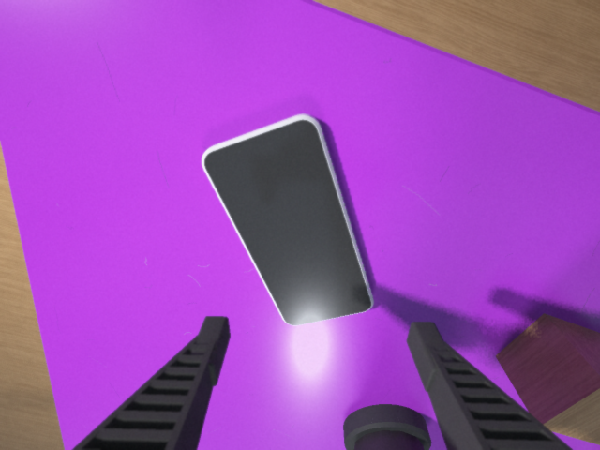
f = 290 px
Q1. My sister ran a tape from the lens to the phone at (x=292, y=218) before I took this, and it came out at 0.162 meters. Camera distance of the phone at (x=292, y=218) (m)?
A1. 0.162 meters

